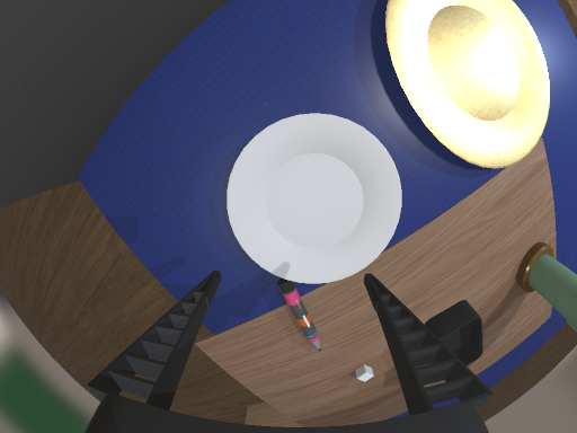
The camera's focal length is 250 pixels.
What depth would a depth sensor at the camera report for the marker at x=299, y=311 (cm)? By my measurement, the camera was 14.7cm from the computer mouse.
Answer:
Approximately 29.6cm.
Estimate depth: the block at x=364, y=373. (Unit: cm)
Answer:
Approximately 33cm.
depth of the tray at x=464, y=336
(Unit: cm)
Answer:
Approximately 32.4cm.
